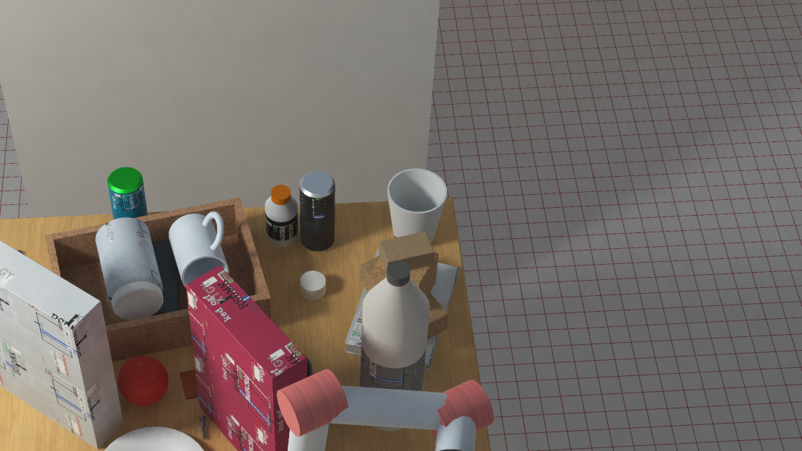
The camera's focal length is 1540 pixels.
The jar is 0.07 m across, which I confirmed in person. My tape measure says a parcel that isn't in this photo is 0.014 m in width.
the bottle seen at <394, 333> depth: 1.8 m
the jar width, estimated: 0.07 m
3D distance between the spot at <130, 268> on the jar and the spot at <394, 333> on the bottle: 0.39 m
